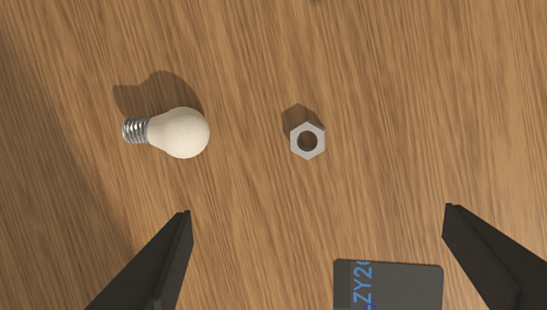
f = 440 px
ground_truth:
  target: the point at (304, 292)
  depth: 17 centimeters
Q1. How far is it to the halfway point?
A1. 8.5 centimeters.

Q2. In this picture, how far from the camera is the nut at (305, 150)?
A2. ~15.3 centimeters.

